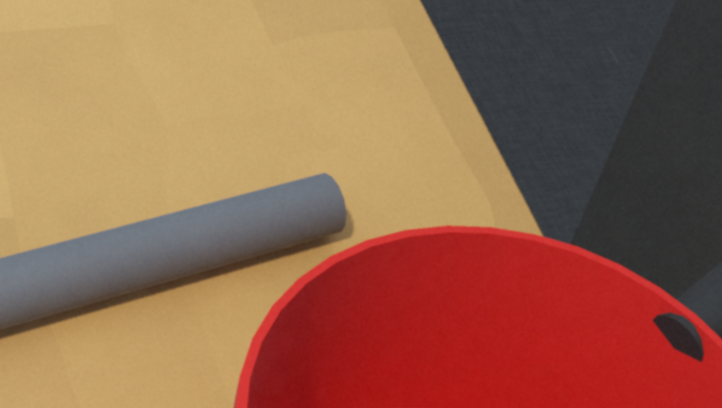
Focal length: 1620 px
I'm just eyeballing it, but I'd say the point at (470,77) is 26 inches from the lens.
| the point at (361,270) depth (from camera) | 20.5 inches |
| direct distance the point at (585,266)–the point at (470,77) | 58.2 inches |
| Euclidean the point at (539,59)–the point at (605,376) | 60.1 inches |
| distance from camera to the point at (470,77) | 78.8 inches |
